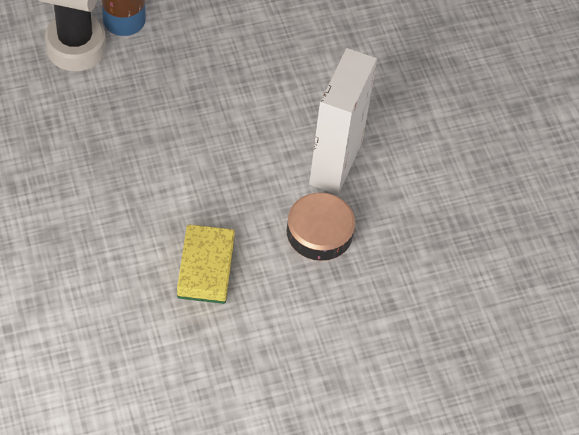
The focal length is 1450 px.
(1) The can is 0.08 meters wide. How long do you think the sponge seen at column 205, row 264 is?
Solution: It's 0.09 meters long.
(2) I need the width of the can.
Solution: I'll go with the given 0.08 meters.
